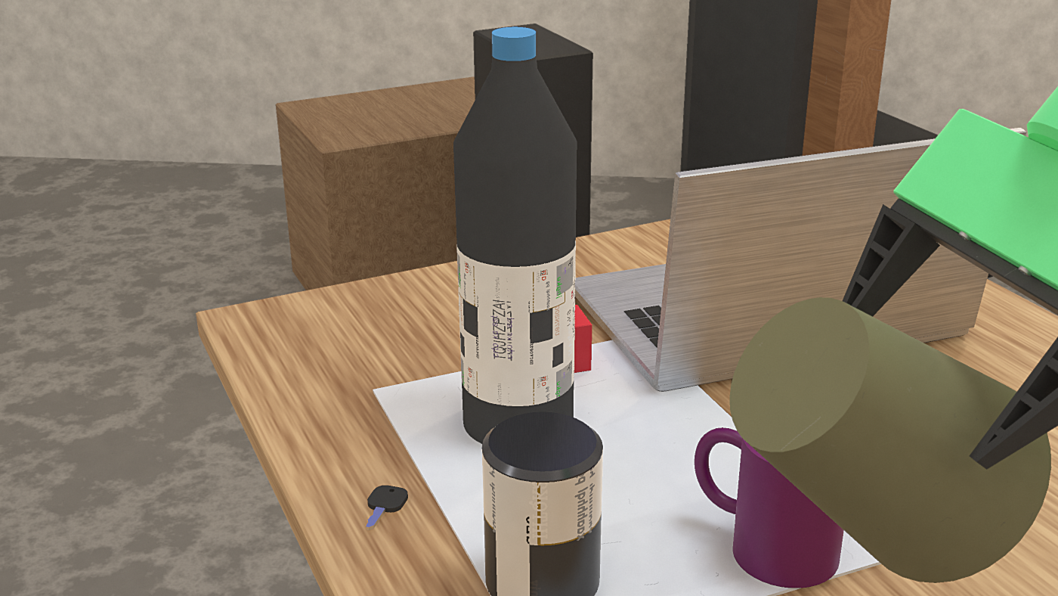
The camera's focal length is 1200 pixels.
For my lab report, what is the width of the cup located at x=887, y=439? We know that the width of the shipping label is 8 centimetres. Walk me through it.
Depth ≈ 45.3 cm
Opposite edges: (841, 528), (933, 348)
Apparent size = √((933 − 841)² + (528 − 348)²) = 202 px
Real size = depth × apparent size ÷ focal length = 45.3 × 202 ÷ 1200 = 7.6 cm
